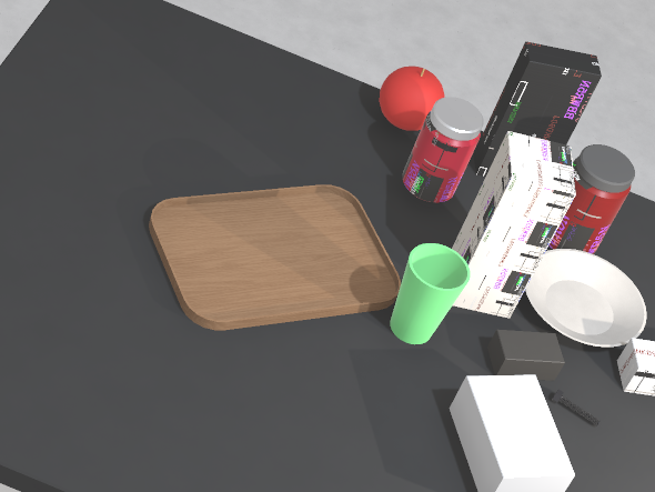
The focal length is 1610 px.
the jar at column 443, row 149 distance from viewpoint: 1.78 meters.
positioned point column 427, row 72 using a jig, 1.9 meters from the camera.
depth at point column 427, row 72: 1.9 meters.
